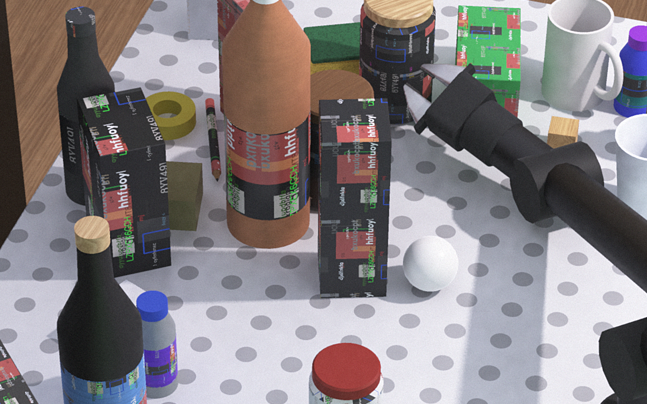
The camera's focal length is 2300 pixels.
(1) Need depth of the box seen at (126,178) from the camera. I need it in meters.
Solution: About 2.29 m.
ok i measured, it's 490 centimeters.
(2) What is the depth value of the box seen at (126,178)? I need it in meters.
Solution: 4.9 m.
